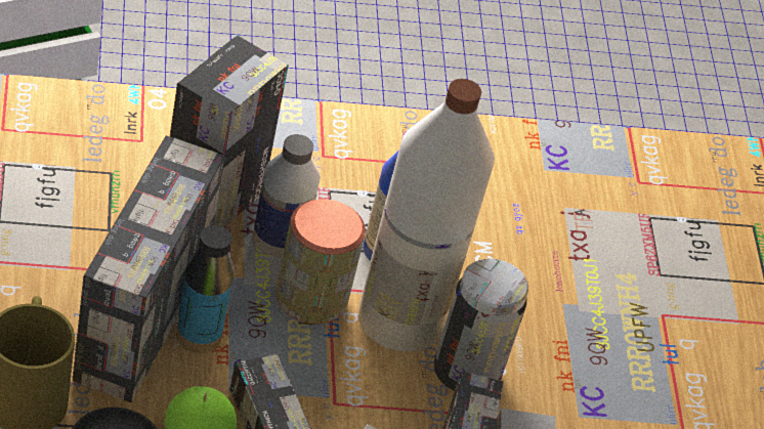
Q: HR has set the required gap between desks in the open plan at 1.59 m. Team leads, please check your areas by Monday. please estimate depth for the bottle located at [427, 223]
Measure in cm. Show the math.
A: True span ≈ 8.6 cm
Edges: (386, 201), (474, 227)
Apparent span = √((474 - 386)² + (227 - 201)²) = 92 px
Focal length ≈ 2160 px
Depth = focal length × true span / apparent span = 2160 × 8.6 / 92 = 201.9 cm
